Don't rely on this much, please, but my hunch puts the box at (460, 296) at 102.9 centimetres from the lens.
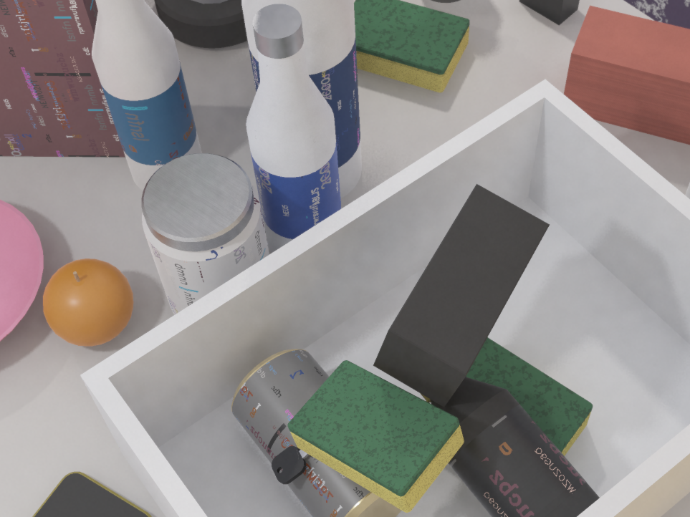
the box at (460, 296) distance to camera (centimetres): 63
